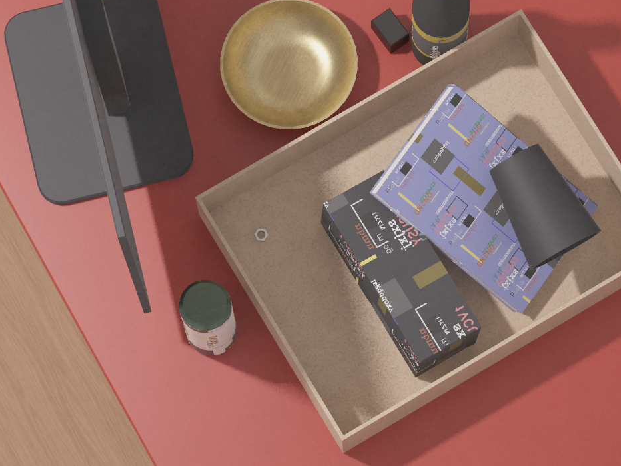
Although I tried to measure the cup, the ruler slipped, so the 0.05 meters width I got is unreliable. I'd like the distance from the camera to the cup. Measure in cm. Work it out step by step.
Actual span ≈ 7.0 cm
Endpoints: (510, 220), (569, 187)
Span in the image = √((569 - 510)² + (220 - 187)²) = 68 px
Focal length ≈ 3070 px
Distance from the camera = focal length × actual span / span in the image = 3070 × 7.0 / 68 = 316.0 cm
